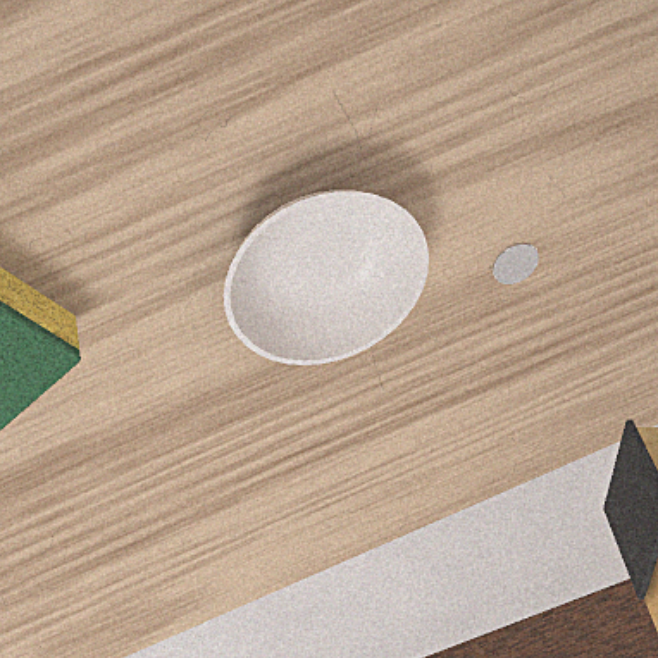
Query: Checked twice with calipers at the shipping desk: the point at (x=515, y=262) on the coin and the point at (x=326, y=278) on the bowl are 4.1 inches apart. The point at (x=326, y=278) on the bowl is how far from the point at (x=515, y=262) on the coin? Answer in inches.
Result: 4.1 inches.
